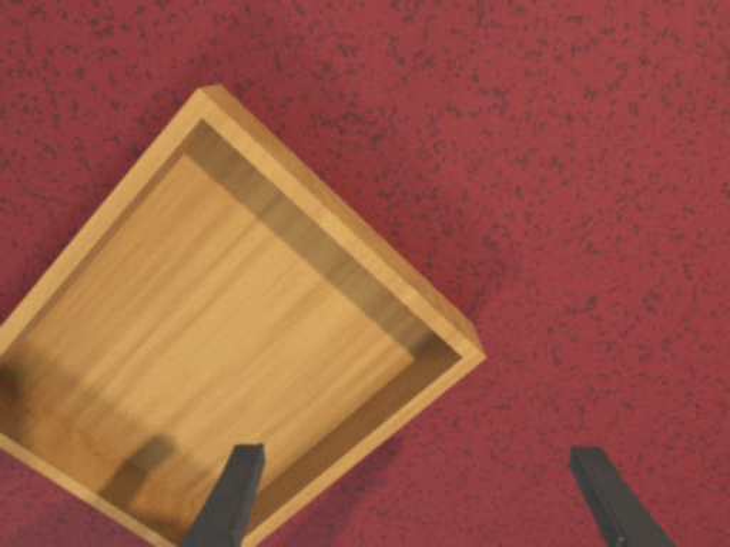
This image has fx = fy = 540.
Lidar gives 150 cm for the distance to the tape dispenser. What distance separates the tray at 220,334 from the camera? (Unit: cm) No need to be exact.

Along the camera's viewing axis, the tray at 220,334 is 23 cm out.

